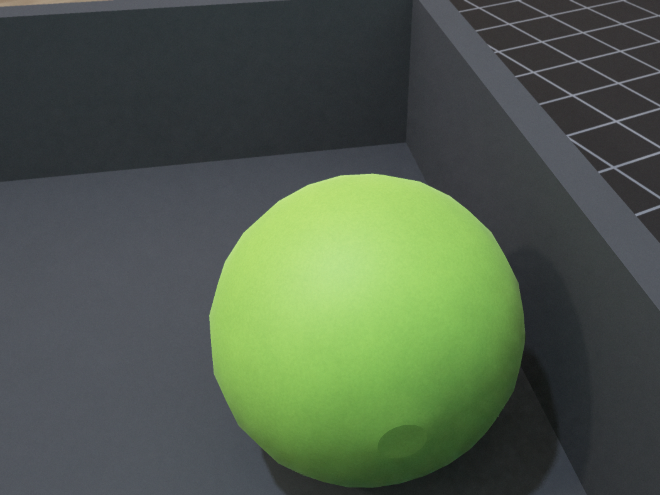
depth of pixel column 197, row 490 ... 207mm.
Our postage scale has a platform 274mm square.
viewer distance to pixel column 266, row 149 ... 348mm.
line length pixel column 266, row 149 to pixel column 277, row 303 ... 193mm.
